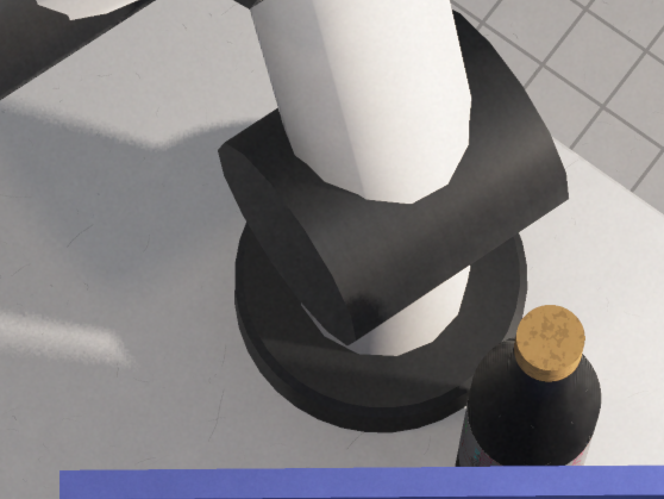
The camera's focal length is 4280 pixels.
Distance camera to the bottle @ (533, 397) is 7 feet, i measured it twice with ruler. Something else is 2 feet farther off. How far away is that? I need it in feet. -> 9 feet
